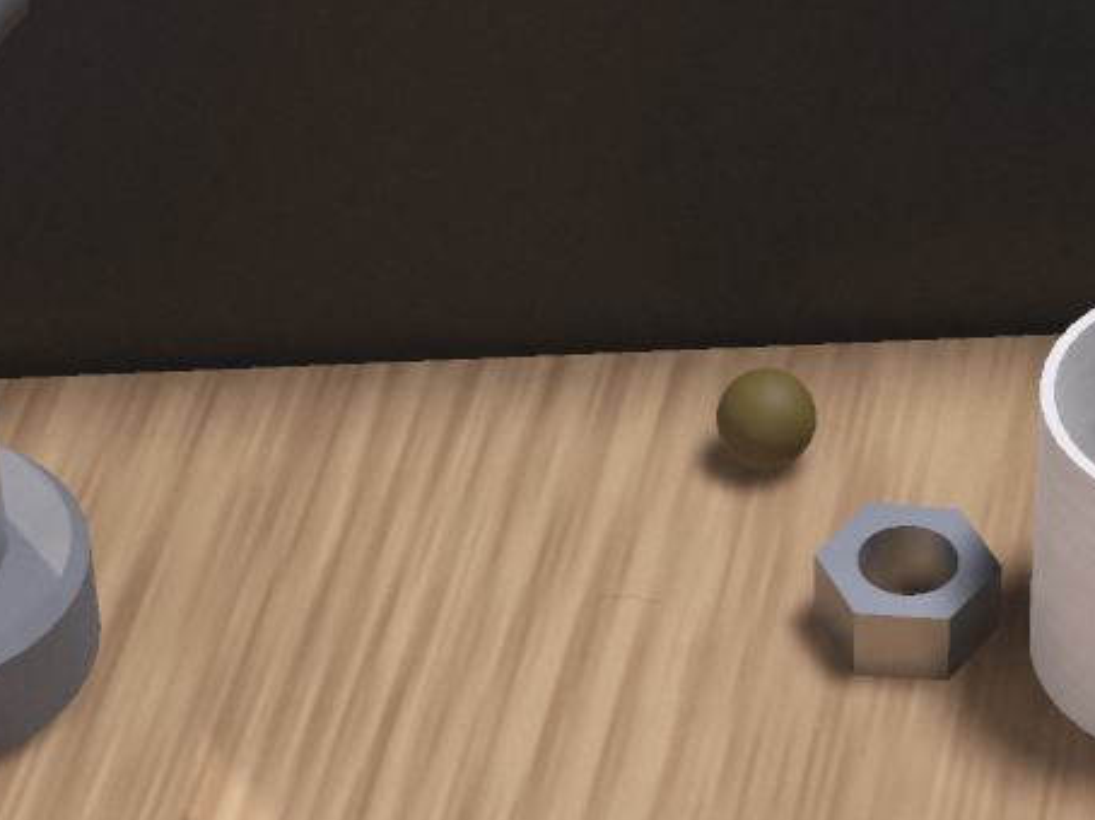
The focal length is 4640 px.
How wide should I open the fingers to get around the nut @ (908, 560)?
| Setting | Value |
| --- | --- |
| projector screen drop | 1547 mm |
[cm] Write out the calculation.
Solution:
Distance ~ 109.9 cm
Edges: (816, 592), (999, 592)
Size in pixels = 999 - 816 = 183 px
Real size = distance * size in pixels / focal length = 109.9 * 183 / 4640 = 4.3 cm
